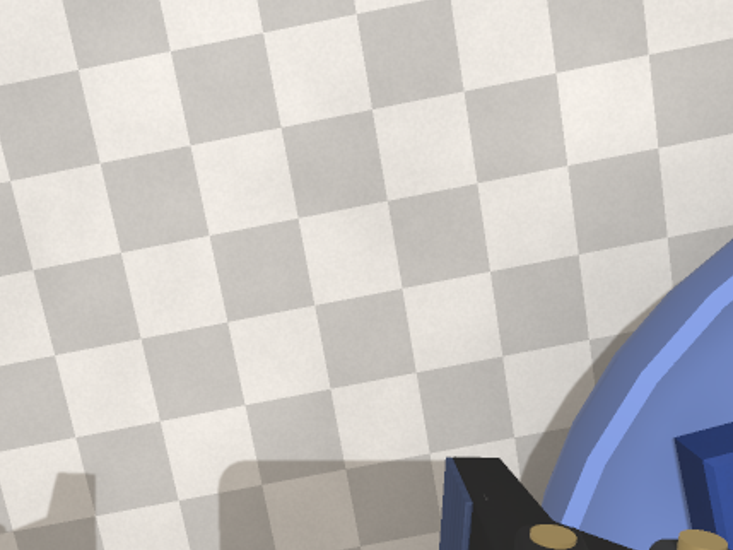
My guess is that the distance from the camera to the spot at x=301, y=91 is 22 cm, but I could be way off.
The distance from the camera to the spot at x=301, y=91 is 18.7 cm.
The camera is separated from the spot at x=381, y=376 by 19.9 cm.
